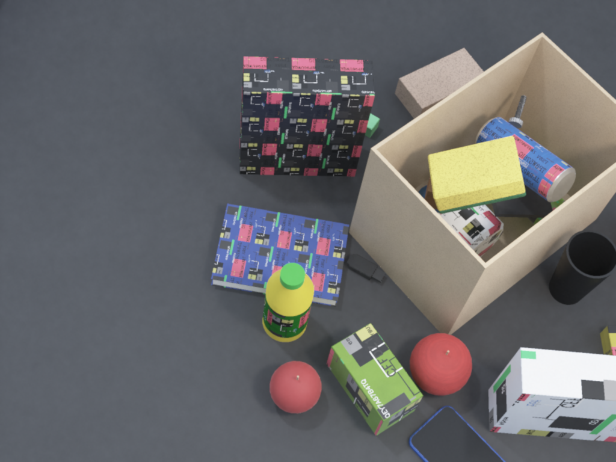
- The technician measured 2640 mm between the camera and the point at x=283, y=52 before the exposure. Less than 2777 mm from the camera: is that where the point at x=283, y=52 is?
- yes
